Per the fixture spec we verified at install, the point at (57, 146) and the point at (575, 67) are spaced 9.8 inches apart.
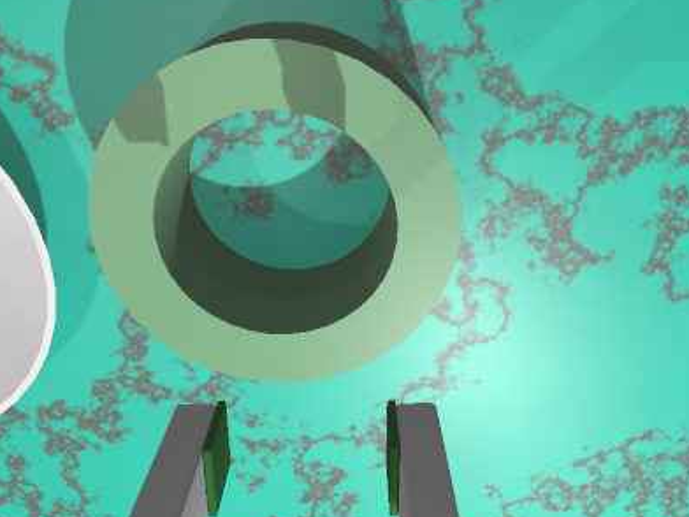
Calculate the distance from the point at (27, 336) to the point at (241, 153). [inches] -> 5.6 inches.
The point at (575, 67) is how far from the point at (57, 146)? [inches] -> 9.8 inches.
